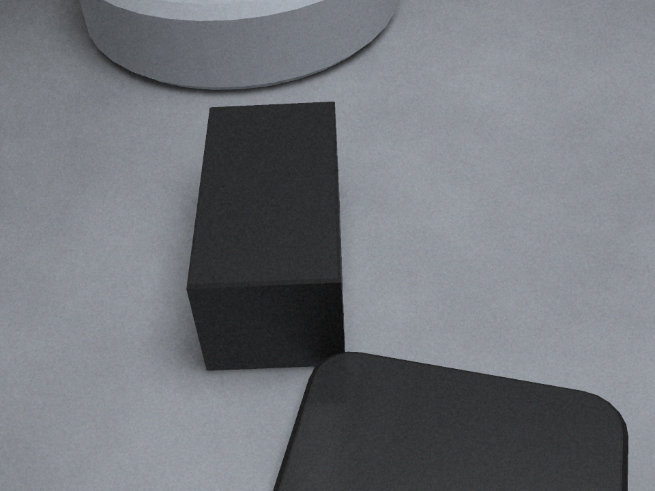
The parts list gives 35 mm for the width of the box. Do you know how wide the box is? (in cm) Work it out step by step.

True size = 3.5 cm (from the question)
There's nothing to calculate: the width is 3.5 cm.
